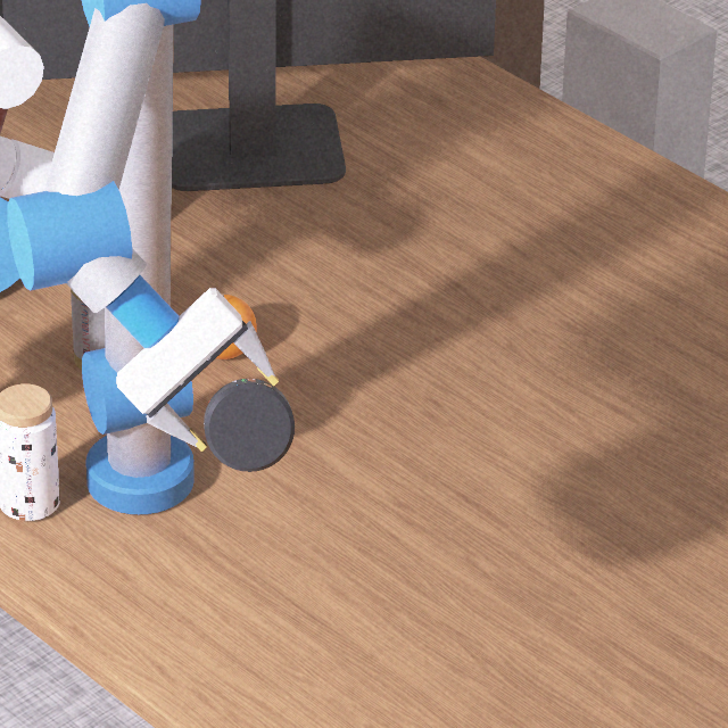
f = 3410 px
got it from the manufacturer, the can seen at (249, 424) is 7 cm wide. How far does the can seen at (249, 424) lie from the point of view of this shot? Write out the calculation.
Physical span ≈ 7.0 cm (from the question)
Endpoints: (204, 425), (294, 425)
Span in the image = 294 − 204 = 90 px
Distance = focal length × physical span / span in the image = 3410 × 7.0 / 90 = 265.2 cm
